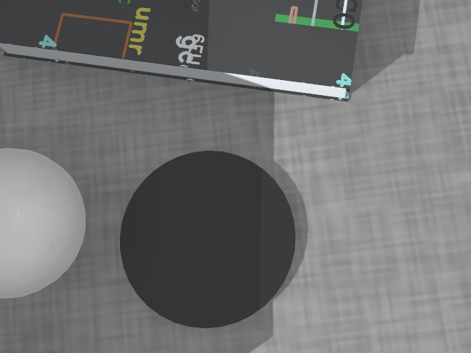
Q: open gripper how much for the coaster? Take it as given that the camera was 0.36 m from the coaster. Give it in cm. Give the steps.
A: Depth ≈ 36.0 cm (from the question)
Endpoints: (120, 239), (294, 239)
Apparent span = 294 - 120 = 174 px
Focal length ≈ 680 px
Physical span = depth · apparent span / focal length = 36.0 · 174 / 680 = 9.2 cm
